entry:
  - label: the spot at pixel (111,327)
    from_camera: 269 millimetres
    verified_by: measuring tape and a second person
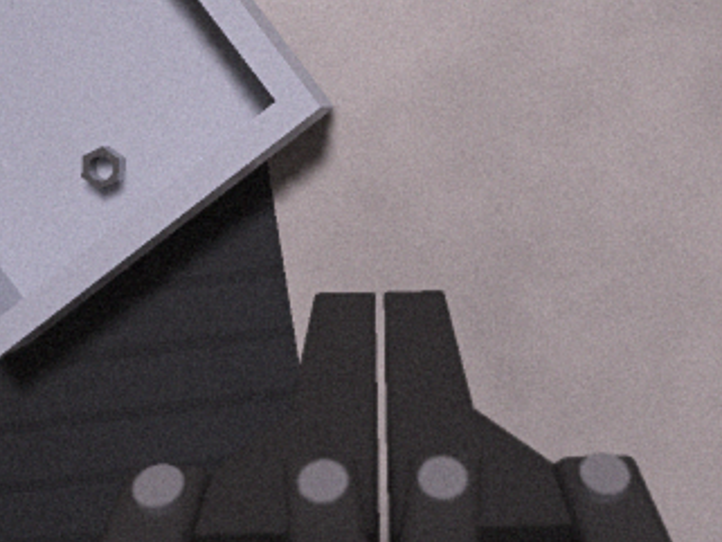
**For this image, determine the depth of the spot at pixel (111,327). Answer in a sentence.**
It's 269 millimetres away.

